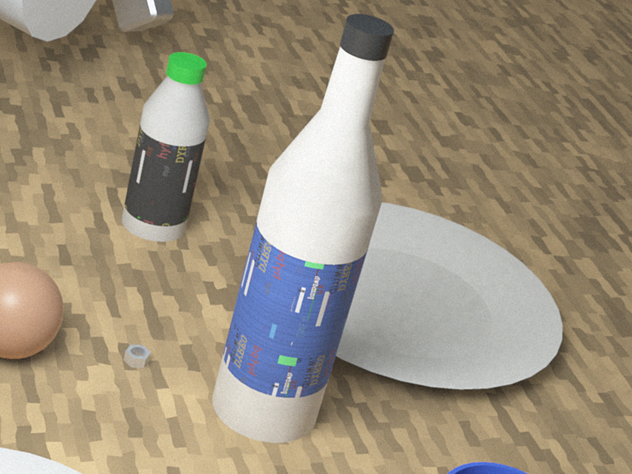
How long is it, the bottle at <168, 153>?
Roughly 158 millimeters.

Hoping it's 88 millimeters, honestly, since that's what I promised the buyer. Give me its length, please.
It's 158 millimeters long.

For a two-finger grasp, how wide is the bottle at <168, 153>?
That'd be about 52 millimeters.

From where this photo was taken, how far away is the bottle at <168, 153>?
Roughly 1095 millimeters from the viewpoint.

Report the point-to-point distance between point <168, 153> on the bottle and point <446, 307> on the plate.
About 264 millimeters apart.

